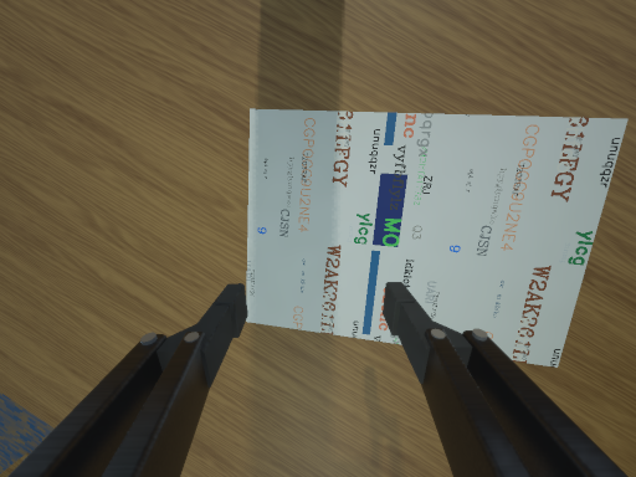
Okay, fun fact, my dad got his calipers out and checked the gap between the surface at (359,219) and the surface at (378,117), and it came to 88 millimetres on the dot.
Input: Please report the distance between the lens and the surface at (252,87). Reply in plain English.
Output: Along the camera's viewing axis, the surface at (252,87) is 213 millimetres out.
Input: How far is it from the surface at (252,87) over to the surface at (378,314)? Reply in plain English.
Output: The segment joining the surface at (252,87) and the surface at (378,314) has a length of 241 millimetres.
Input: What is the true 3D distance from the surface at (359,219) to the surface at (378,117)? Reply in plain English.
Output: Measured point to point, the surface at (359,219) and the surface at (378,117) are 88 millimetres apart.
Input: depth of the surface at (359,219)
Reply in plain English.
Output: Relative to the camera, the surface at (359,219) sits at a depth of 218 millimetres.
